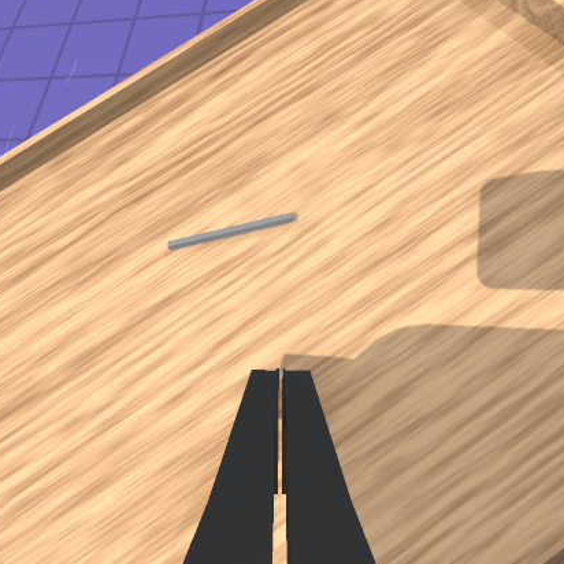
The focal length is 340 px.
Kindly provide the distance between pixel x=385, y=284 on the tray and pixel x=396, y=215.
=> 2.5 cm
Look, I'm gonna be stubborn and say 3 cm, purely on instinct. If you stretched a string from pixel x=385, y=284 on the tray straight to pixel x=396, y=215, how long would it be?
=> 2.5 cm
